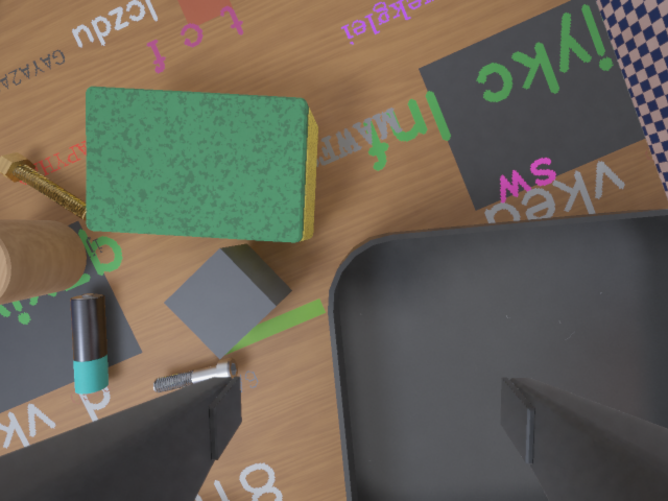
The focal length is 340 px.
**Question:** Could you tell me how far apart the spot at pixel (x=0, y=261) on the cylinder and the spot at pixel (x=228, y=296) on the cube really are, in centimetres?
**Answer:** 9.5 centimeters

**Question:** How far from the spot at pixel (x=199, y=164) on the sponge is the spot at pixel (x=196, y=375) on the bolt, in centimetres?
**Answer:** 11 centimeters

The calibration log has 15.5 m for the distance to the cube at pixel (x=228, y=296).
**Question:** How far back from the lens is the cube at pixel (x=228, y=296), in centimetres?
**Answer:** That 15.5 m doesn't fit this picture. I'd estimate 15.5 centimeters.

